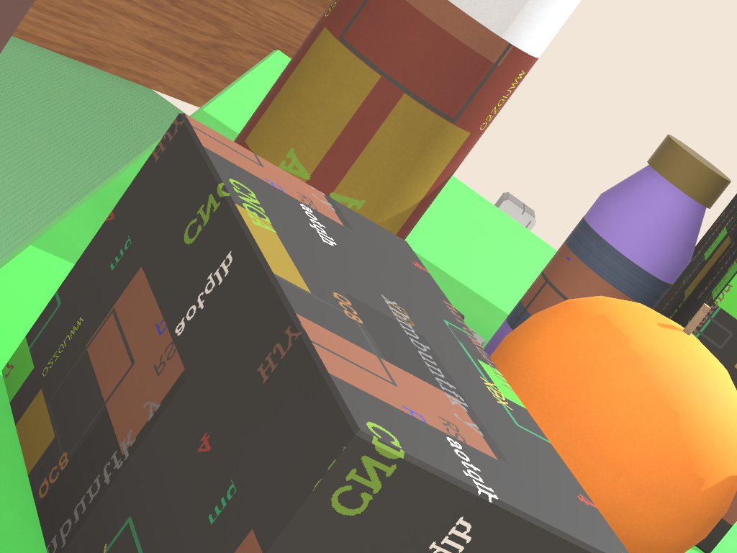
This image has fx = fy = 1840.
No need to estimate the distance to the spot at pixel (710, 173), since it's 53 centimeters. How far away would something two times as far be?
106 centimeters
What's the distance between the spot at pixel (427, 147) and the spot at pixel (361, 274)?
roughly 13.1 centimeters
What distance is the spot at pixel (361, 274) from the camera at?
roughly 28.6 centimeters
